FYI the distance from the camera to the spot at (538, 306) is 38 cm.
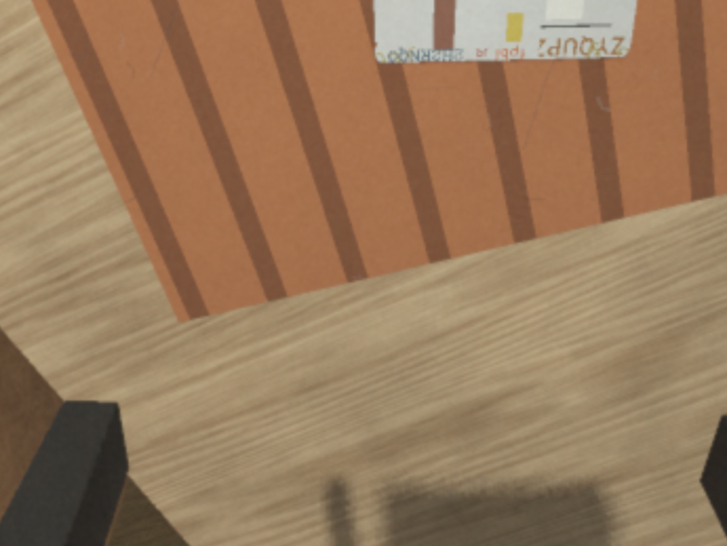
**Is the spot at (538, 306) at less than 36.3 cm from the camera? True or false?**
false

